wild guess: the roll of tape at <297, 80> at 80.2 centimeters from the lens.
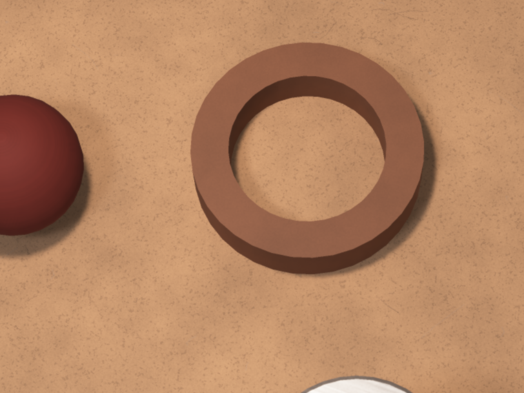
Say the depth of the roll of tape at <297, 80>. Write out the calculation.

Actual span ≈ 11.1 cm
Edge pixels: (191, 158), (423, 158)
Apparent span = 423 - 191 = 232 px
Focal length ≈ 1790 px
Distance from the camera = focal length * actual span / apparent span = 1790 * 11.1 / 232 = 85.6 cm
